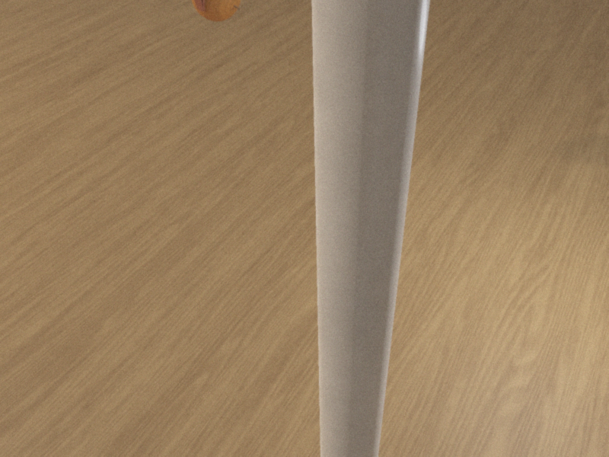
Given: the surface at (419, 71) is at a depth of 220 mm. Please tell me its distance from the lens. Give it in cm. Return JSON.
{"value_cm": 22}

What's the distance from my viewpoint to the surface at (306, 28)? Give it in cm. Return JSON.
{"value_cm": 151.9}

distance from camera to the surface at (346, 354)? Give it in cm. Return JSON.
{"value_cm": 31.9}

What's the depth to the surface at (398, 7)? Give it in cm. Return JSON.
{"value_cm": 19.4}

